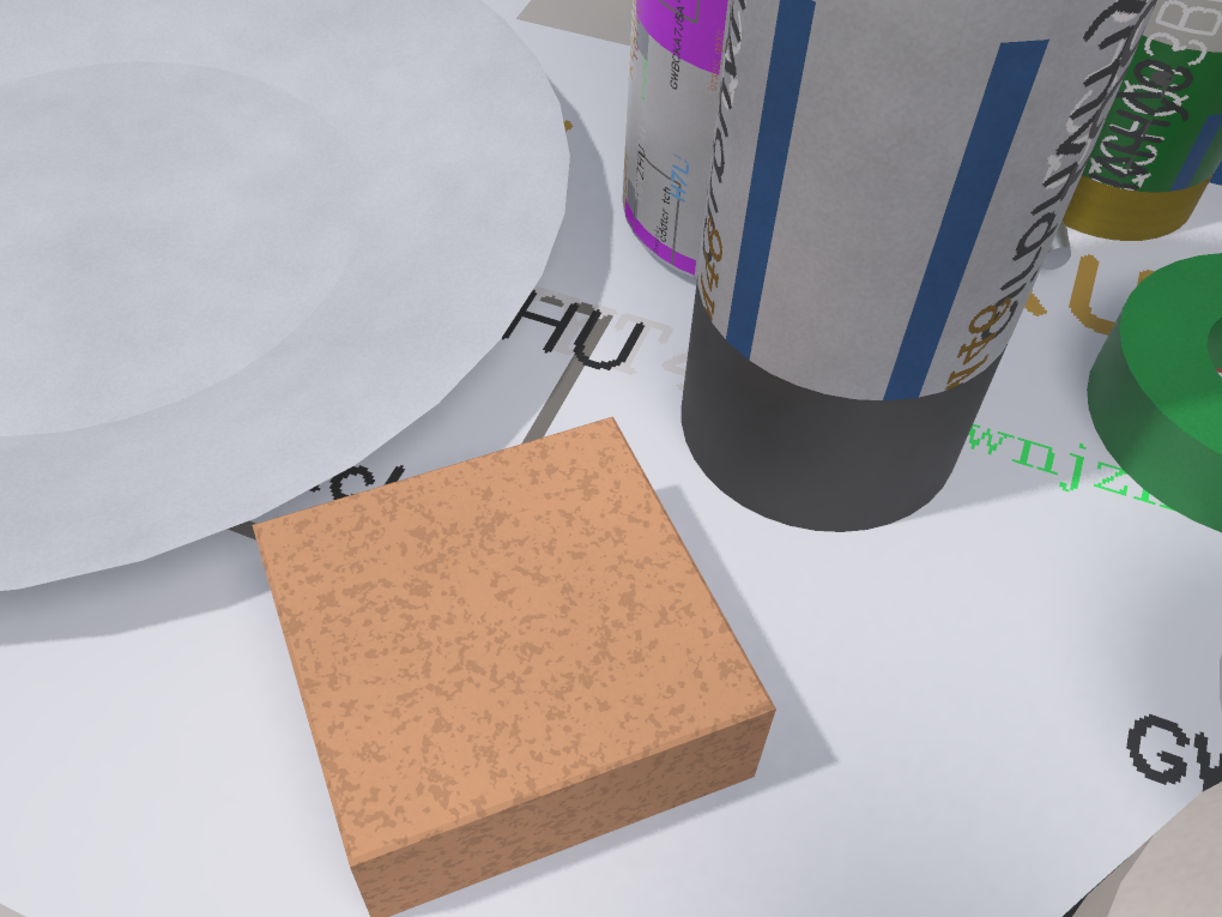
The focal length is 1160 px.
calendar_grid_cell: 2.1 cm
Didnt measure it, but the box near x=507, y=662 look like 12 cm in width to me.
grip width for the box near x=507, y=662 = 7 cm.
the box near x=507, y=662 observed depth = 19 cm.
